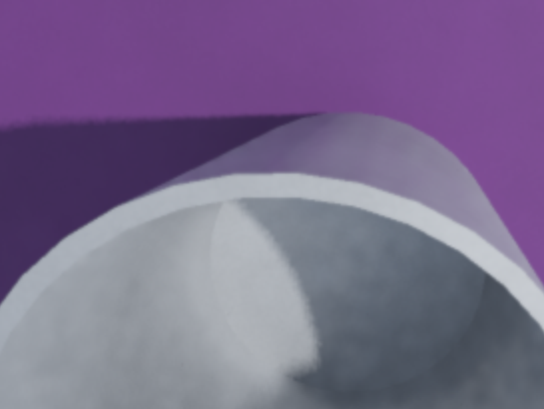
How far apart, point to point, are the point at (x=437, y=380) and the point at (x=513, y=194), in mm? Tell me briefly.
It's about 41 mm.
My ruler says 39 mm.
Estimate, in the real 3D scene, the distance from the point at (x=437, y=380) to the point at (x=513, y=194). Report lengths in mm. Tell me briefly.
39 mm, going by the figure you gave.
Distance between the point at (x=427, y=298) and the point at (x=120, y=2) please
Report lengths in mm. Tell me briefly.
Straight line: 80 mm.
